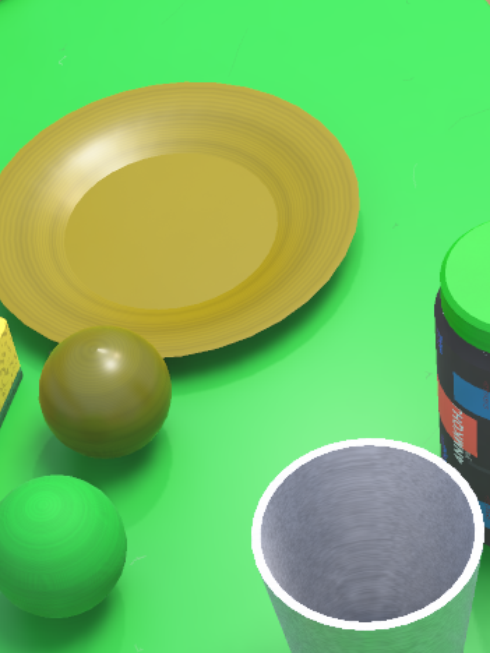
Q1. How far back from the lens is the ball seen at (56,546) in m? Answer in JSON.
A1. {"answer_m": 0.705}

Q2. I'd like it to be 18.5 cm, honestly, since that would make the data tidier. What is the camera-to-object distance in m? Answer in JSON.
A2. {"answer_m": 0.705}

